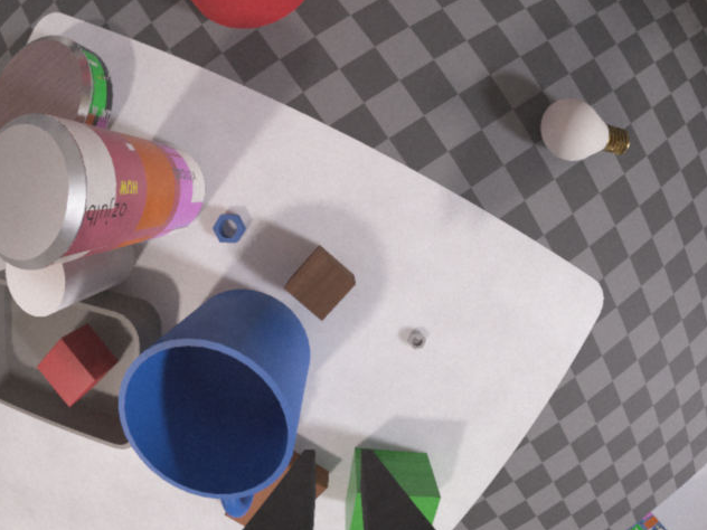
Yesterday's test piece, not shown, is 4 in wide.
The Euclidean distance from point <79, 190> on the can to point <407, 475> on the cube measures 9 in.
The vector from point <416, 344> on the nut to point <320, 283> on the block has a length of 3 in.
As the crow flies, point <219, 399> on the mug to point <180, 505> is 4 in.
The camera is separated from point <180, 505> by 11 in.
